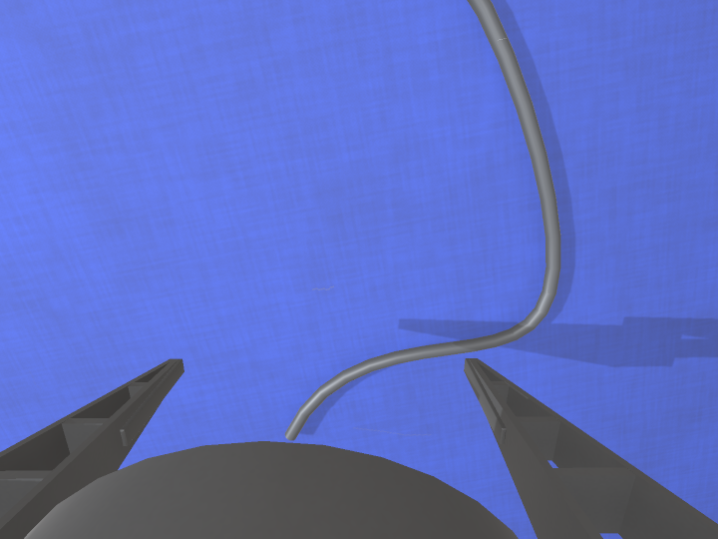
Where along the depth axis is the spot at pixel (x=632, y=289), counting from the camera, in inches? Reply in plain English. Approximately 6.9in.
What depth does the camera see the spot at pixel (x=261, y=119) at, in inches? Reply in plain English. Looks like 5.8in.
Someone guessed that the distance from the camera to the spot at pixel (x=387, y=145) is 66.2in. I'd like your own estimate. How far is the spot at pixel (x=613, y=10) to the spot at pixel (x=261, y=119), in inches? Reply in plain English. My estimate is 5.5in.
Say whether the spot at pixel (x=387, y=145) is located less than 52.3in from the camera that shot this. Yes.
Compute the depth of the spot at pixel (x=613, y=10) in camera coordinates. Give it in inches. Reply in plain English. Approximately 5.5in.
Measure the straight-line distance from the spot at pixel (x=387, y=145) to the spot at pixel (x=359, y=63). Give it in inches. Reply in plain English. roughly 1.2in
